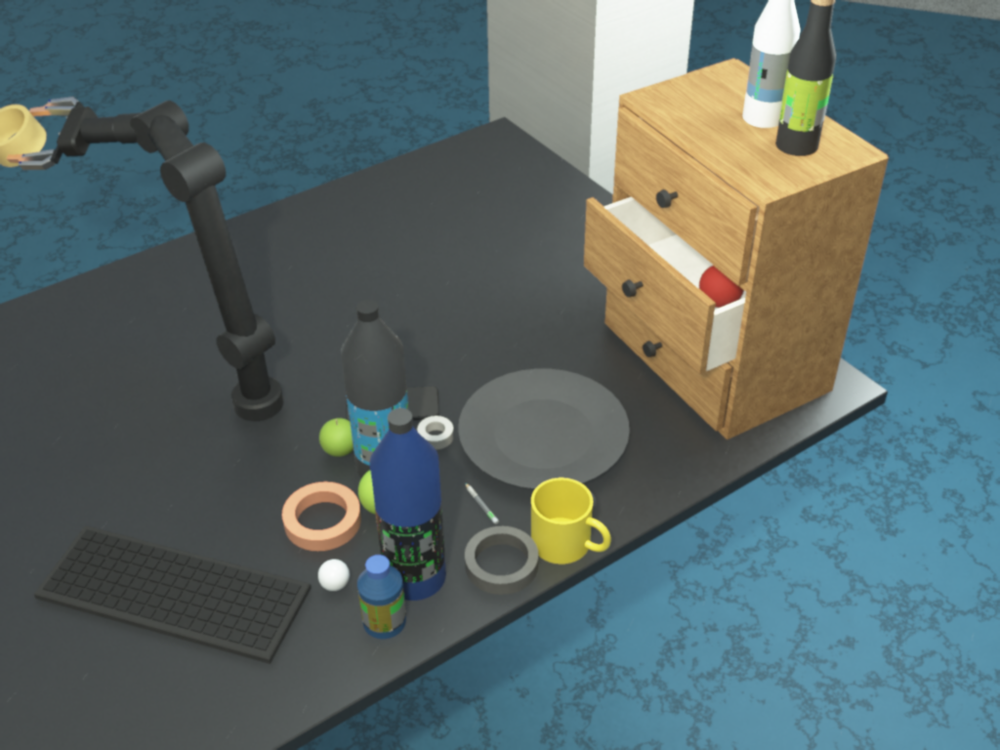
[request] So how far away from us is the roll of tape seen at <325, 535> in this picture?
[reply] 1.71 m
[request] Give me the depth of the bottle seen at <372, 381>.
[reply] 1.67 m
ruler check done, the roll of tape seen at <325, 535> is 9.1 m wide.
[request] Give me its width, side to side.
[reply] It looks closer to 0.11 m, so I'd double-check that 9.1 m.
